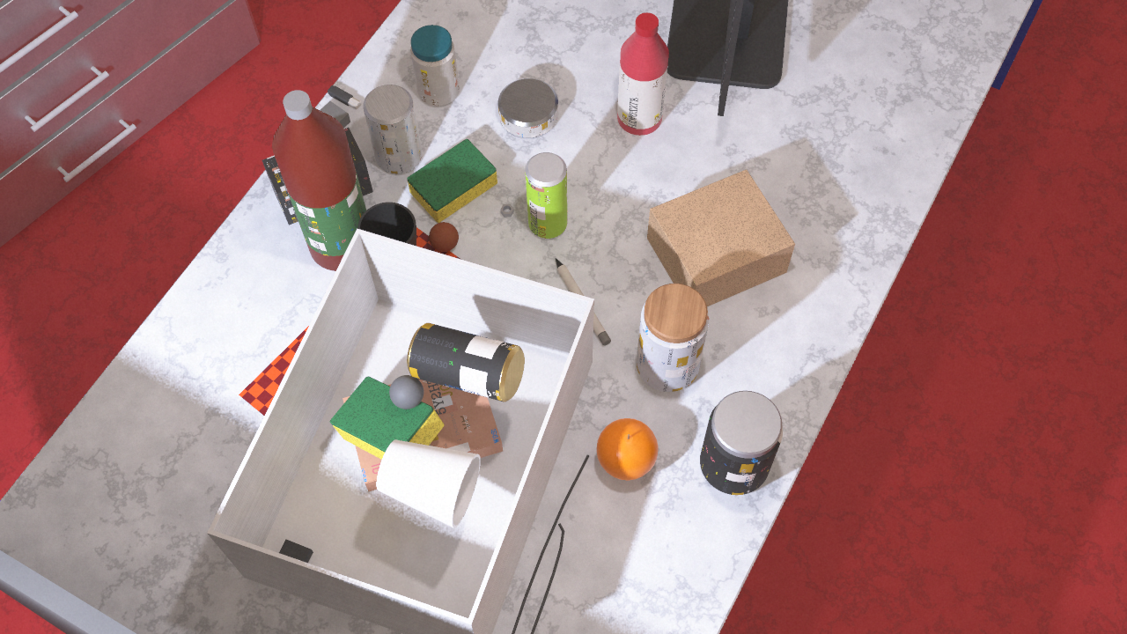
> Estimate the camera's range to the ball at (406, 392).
1.43m
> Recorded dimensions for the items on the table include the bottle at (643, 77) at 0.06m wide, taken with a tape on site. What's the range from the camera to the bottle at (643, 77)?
1.59m
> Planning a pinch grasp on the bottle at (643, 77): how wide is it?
0.06m
